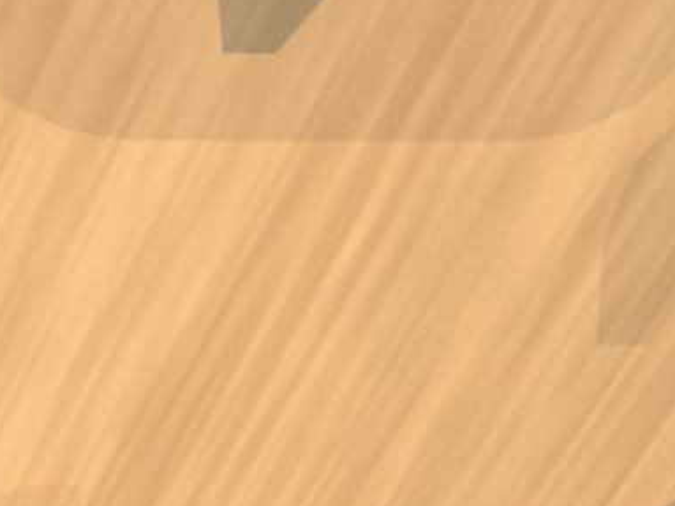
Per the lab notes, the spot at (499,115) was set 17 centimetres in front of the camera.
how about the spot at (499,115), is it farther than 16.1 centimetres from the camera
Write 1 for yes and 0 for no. 1
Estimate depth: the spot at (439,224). Roughly 17.4 centimetres.
